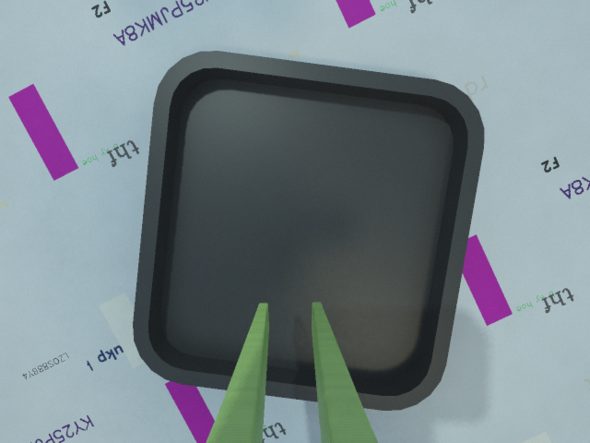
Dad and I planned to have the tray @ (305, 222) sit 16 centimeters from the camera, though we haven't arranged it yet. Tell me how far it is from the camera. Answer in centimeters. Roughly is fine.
15
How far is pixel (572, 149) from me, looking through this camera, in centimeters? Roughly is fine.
15
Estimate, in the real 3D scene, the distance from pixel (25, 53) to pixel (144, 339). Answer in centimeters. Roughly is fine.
15
